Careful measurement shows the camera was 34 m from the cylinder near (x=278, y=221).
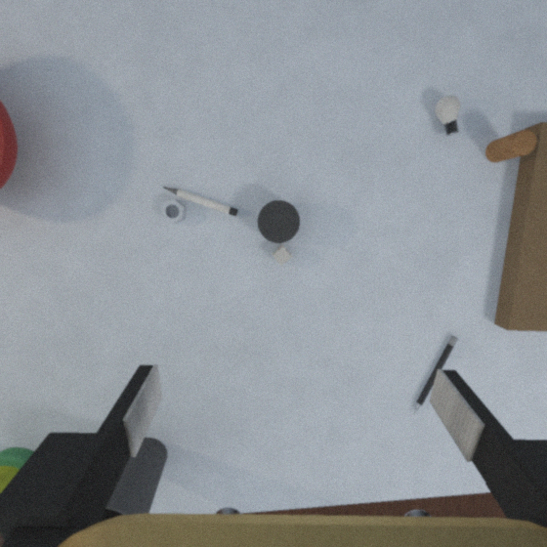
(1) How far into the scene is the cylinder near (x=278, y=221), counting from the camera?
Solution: It looks closer to 34.3 cm, so I'd double-check that 34 m.
